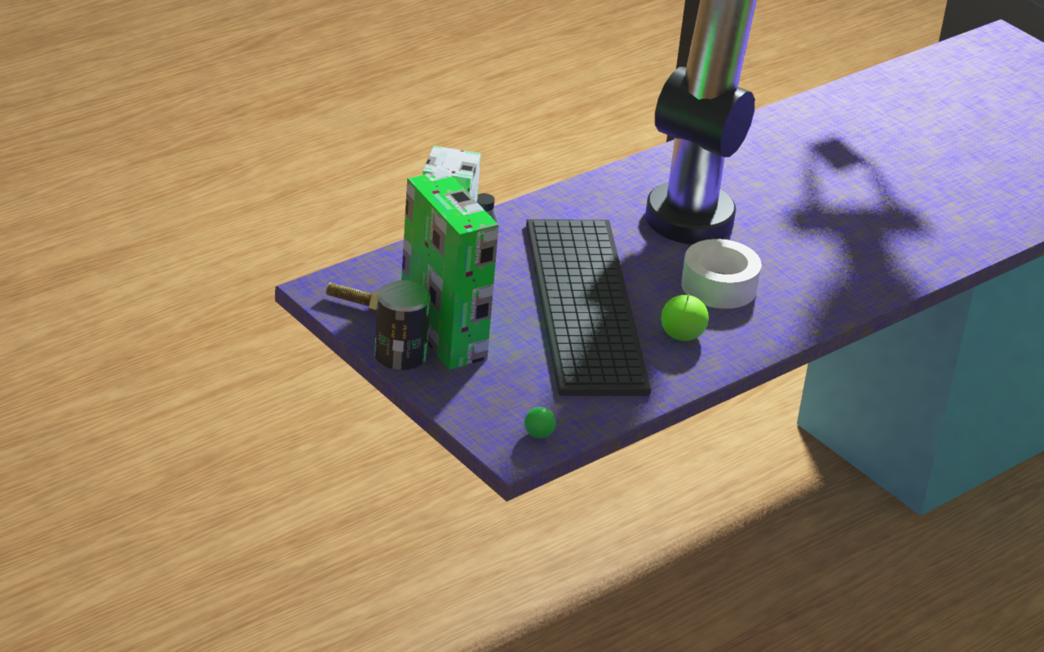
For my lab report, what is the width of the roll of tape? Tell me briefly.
Probably around 0.11 m.
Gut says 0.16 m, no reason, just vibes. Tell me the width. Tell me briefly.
0.11 m, roughly.
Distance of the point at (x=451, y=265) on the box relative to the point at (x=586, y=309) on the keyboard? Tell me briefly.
Somewhere around 0.29 m.
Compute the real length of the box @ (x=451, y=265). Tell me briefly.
Estimated 0.26 m.
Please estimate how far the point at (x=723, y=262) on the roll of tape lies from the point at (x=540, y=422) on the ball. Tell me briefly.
That's roughly 0.52 m.
